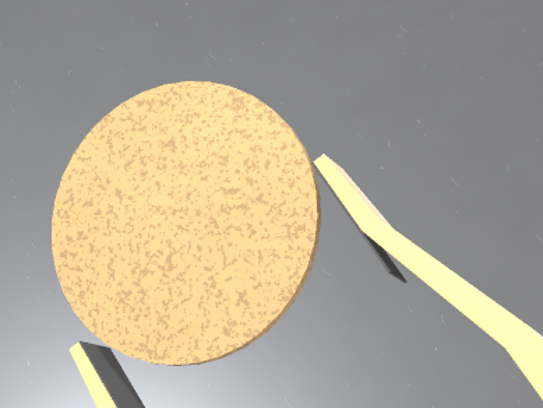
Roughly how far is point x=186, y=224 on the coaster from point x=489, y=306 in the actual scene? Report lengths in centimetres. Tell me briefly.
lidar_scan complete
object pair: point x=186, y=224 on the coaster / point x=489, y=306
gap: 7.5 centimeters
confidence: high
The answer is 7.5 centimeters.

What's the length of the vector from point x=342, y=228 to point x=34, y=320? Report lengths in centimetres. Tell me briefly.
It comes to 24 centimeters.

